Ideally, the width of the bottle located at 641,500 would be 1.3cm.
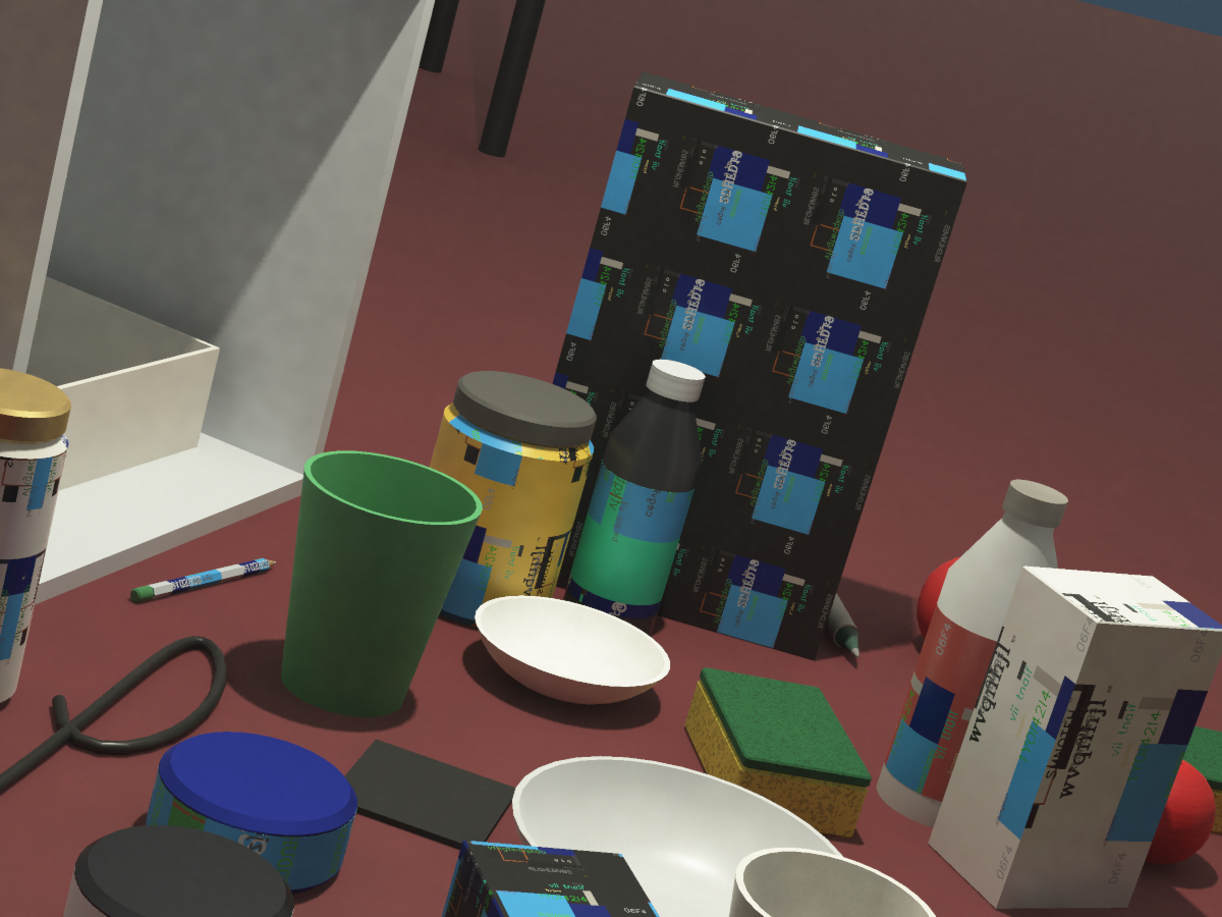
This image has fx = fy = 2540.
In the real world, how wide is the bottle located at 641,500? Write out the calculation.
Depth ≈ 139.7 cm
Endpoints: (597, 479), (688, 506)
Span in pixels = sqrt((688 - 597)^2 + (506 - 479)^2) = 95 px
True span = depth * span in pixels / focal length = 139.7 * 95 / 2540 = 5.2 cm
